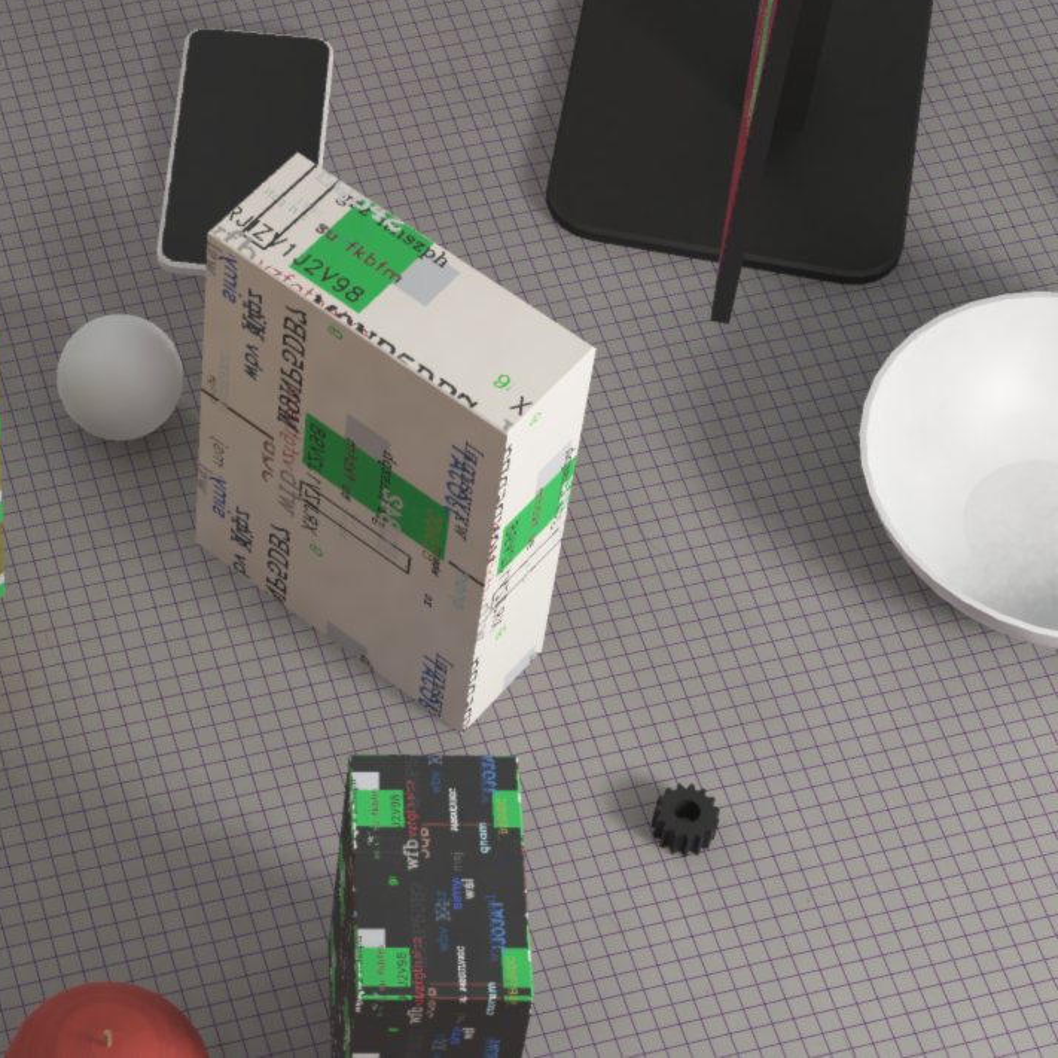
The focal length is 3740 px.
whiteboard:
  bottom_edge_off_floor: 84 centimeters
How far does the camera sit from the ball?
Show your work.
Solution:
Actual span ≈ 5.6 cm
Endpoints: (57, 377), (182, 377)
Span in the image = 182 - 57 = 125 px
Distance from the camera = focal length × actual span / span in the image = 3740 × 5.6 / 125 = 167.6 cm
